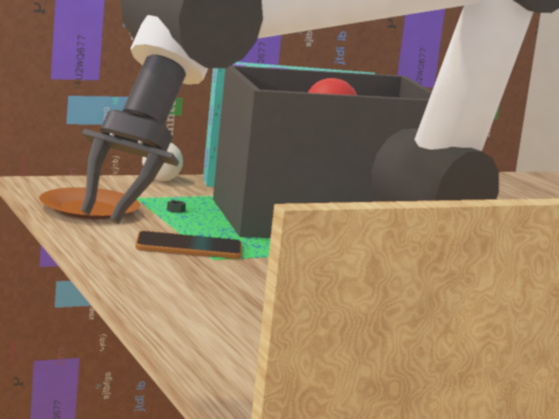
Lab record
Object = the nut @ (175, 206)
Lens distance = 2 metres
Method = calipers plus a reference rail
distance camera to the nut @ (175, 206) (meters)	2
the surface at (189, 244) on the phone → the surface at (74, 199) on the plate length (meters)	0.26
